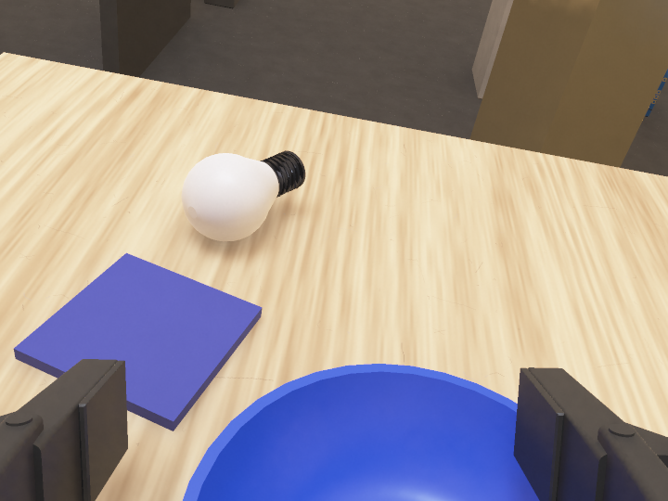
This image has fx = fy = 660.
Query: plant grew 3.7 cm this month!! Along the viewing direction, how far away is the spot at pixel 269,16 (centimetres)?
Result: ~233.8 cm.
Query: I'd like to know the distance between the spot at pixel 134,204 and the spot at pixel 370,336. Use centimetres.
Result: ~11.5 cm.
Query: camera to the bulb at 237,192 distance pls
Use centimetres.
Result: ~24.3 cm.
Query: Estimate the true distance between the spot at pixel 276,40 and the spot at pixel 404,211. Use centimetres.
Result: ~199 cm.
